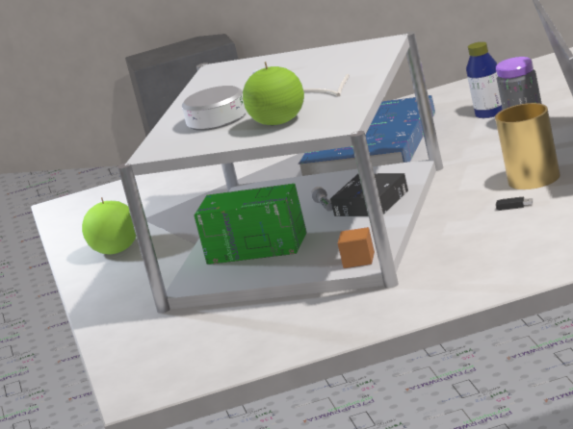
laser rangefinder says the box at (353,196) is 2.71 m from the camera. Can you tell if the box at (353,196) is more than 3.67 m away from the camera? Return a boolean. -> False
